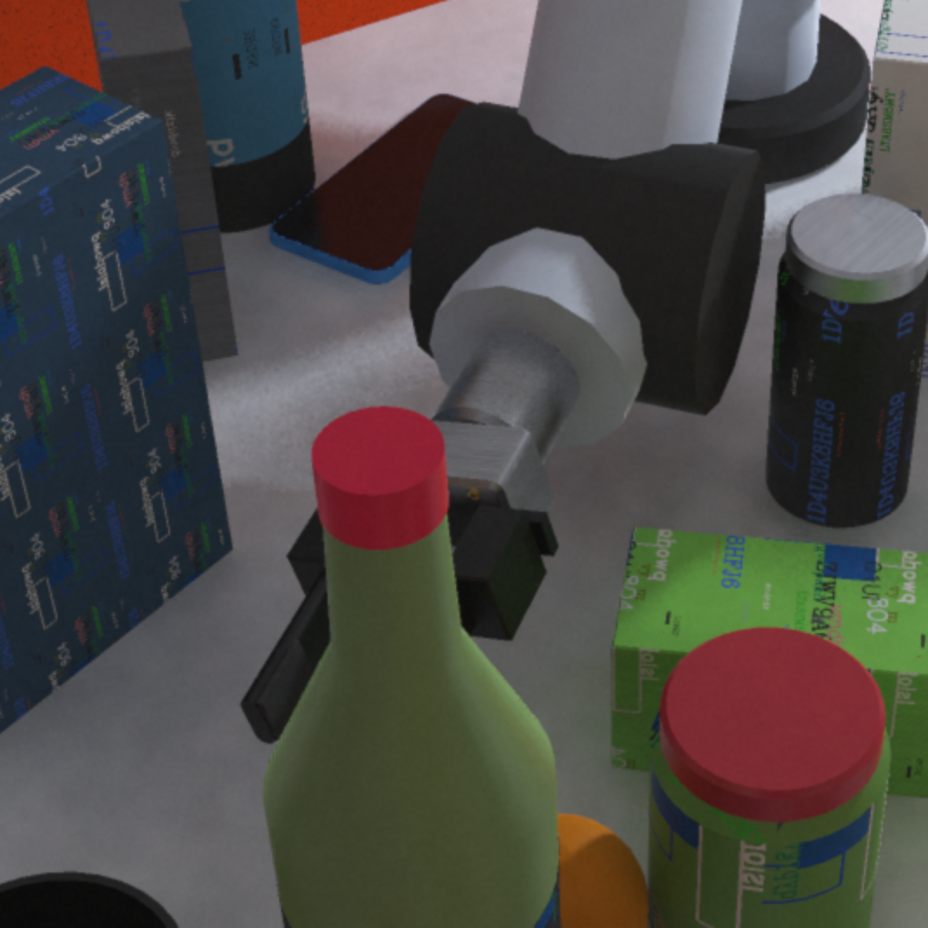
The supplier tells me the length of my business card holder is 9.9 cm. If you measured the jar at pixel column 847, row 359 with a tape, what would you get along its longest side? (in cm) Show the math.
Depth ≈ 85.9 cm
Endpoints: (839, 525), (860, 194)
Size in the image = √((860 − 839)² + (525 − 194)²) = 332 px
Focal length ≈ 2110 px
True size = depth × size in the image ÷ focal length = 85.9 × 332 ÷ 2110 = 13.5 cm
